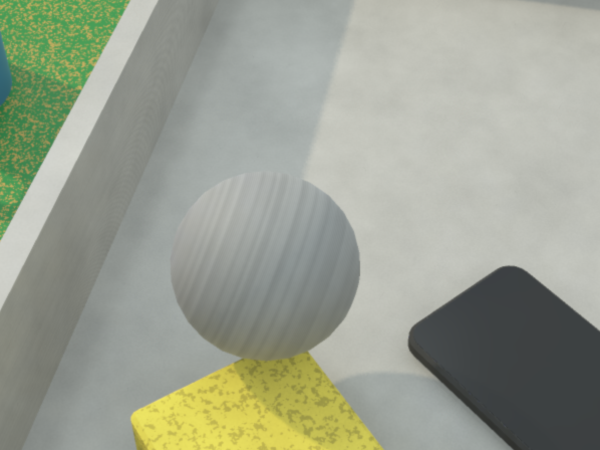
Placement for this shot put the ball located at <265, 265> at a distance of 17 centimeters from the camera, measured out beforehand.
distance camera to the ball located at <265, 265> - 17 centimeters.
